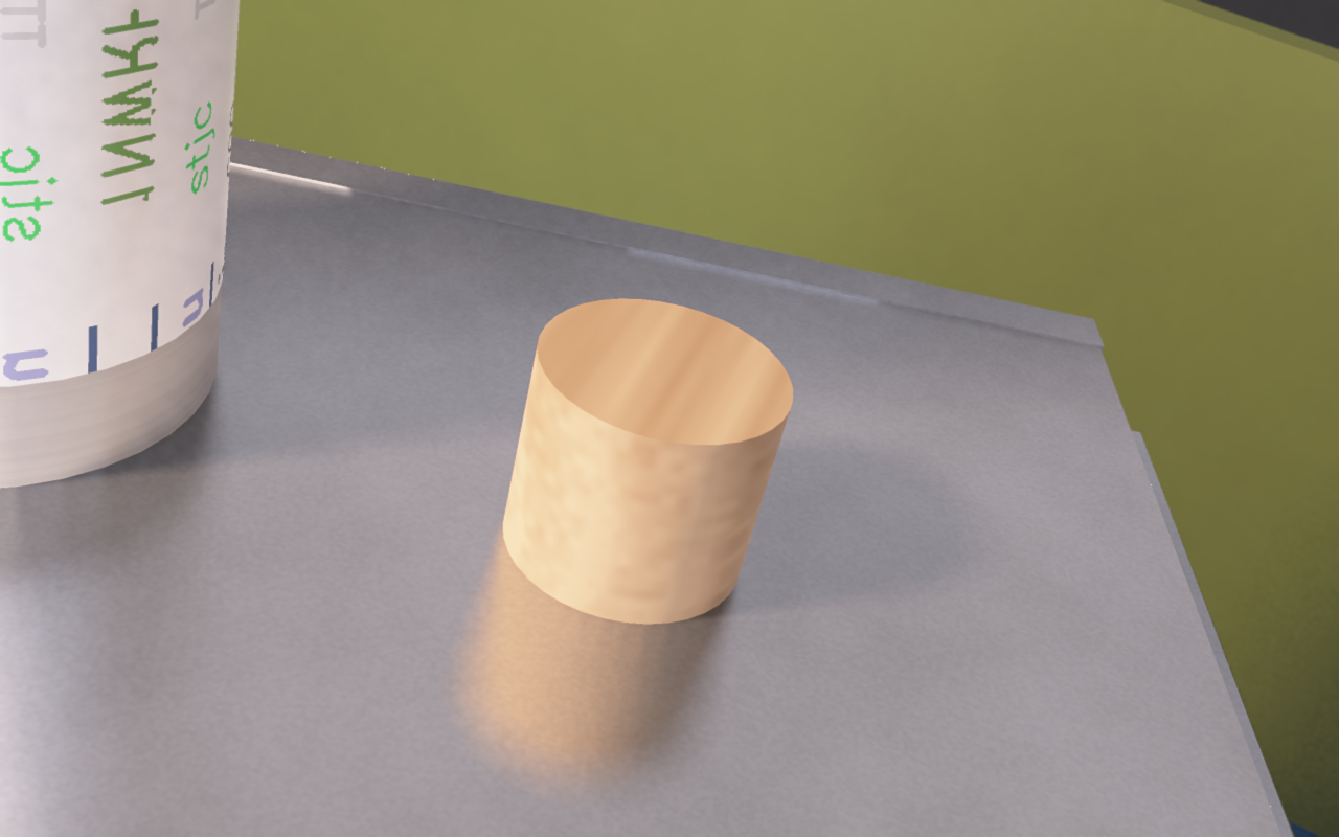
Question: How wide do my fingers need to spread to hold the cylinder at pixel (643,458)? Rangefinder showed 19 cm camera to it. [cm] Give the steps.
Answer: Depth ≈ 19.0 cm (as stated)
Opposite edges: (522, 427), (763, 496)
Size in the image = √((763 - 522)² + (496 - 427)²) = 251 px
Focal length ≈ 1550 px
True size = depth × size in the image / focal length = 19.0 × 251 / 1550 = 3.1 cm
